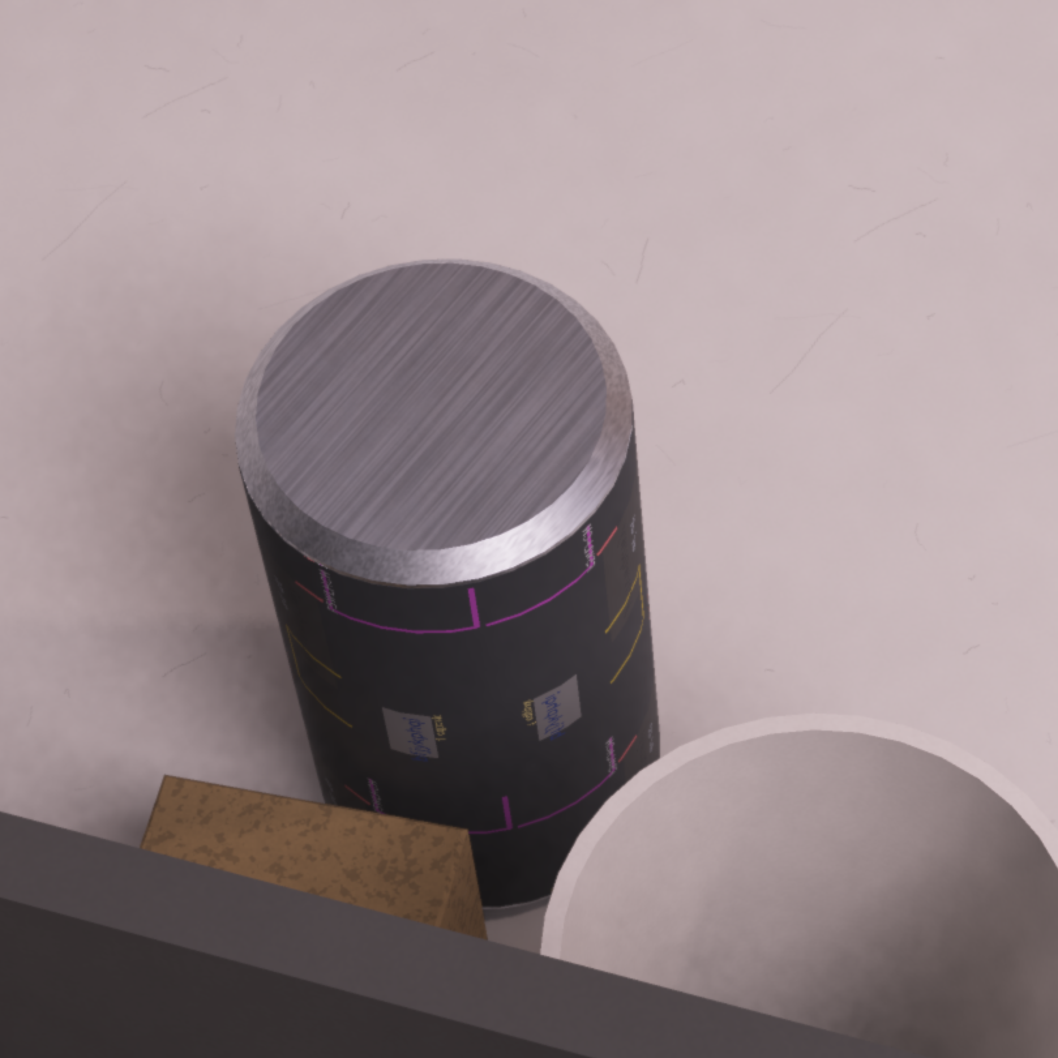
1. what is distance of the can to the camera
54.7cm.
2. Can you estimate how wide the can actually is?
6.4cm.
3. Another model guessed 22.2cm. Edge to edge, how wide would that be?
6.4cm.
